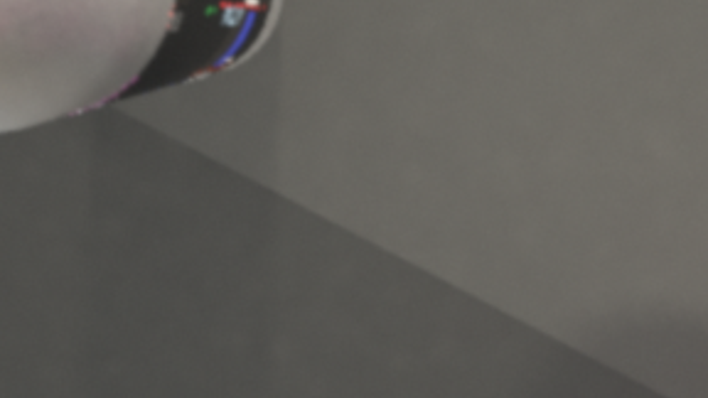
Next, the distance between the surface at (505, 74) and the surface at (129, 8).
About 14 cm apart.
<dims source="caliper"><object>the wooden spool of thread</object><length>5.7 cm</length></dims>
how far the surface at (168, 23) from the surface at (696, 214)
~18.7 cm
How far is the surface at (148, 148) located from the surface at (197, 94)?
They're about 2.6 cm apart.
